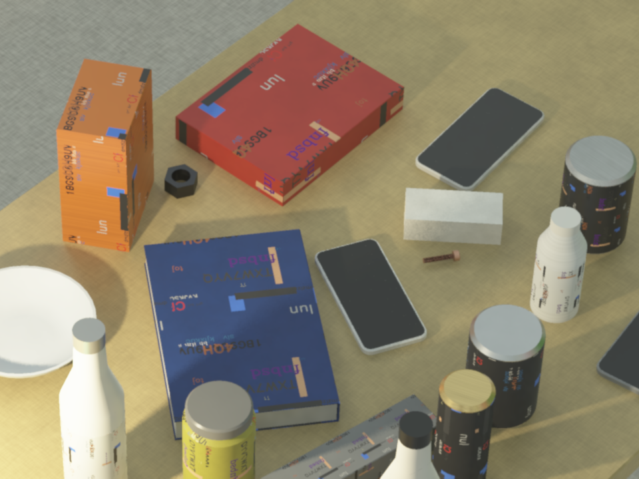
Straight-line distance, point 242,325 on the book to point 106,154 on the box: 0.7 ft.
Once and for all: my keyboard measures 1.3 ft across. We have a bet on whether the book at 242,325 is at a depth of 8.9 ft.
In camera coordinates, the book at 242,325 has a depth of 9 ft.
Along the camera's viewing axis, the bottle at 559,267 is 9 ft out.
